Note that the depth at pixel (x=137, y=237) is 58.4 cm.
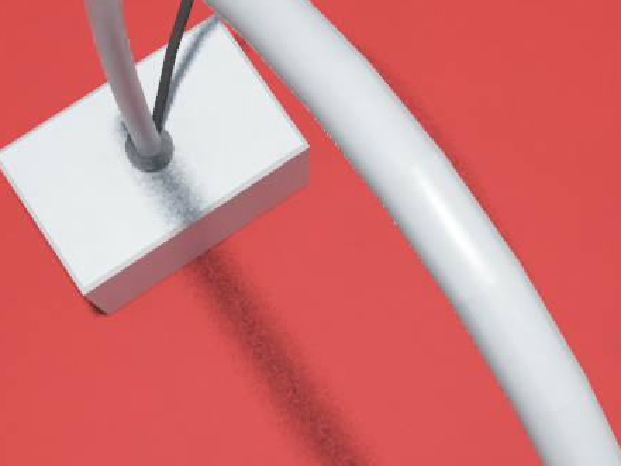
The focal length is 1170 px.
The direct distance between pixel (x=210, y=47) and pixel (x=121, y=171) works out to 7.9 cm.
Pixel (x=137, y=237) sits 58.4 cm from the camera.
